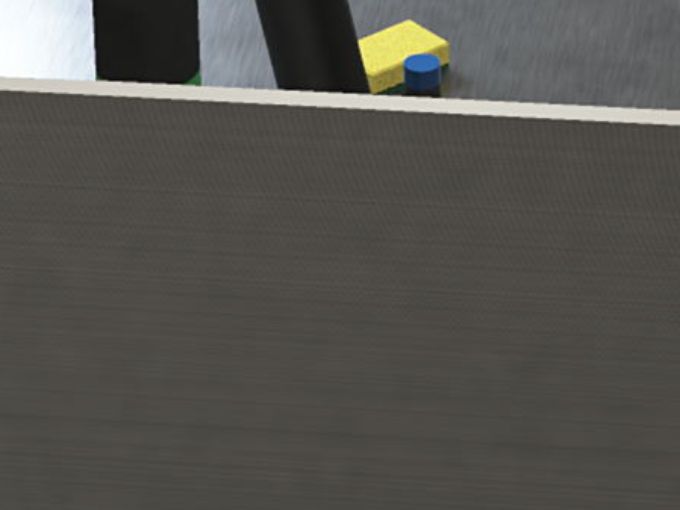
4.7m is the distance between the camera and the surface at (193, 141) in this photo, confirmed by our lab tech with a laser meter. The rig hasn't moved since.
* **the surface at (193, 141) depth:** 4.7m
